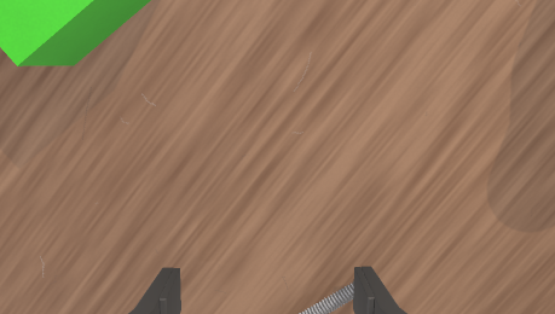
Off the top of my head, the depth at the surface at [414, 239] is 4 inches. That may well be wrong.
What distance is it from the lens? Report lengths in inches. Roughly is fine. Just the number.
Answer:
6
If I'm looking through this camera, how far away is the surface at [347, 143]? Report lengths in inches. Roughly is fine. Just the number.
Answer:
6
